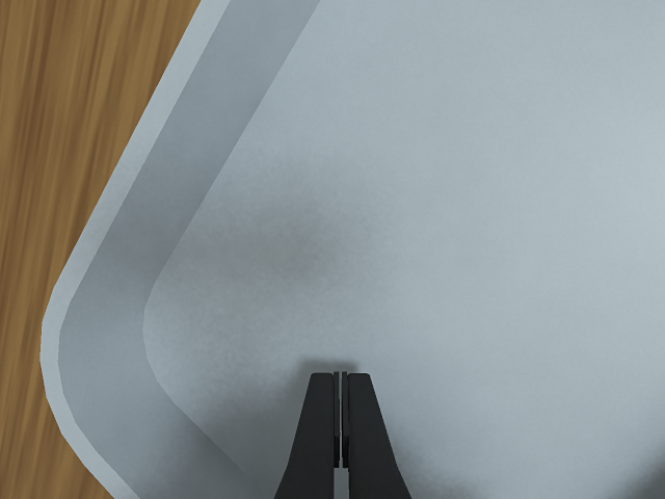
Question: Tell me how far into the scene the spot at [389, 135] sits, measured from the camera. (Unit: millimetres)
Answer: 137 millimeters

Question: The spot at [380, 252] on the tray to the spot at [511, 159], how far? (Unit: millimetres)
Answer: 45 millimeters

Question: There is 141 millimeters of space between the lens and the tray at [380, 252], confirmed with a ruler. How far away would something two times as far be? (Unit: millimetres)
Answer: 282 millimeters

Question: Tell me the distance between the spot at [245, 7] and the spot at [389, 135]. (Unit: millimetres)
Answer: 51 millimeters

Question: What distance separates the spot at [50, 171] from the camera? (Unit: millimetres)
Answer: 187 millimeters

